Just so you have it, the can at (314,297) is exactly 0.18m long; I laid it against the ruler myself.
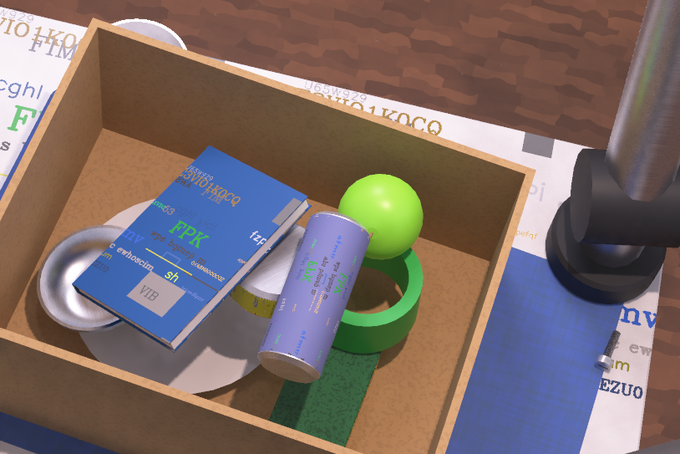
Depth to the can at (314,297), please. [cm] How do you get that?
Physical size = 18.0 cm (as stated)
Endpoints: (284, 378), (344, 215)
Apparent size = sqrt((344 - 284)^2 + (378 - 215)^2) = 174 px
Focal length ≈ 1660 px
Distance = focal length * physical size / apparent size = 1660 * 18.0 / 174 = 171.7 cm
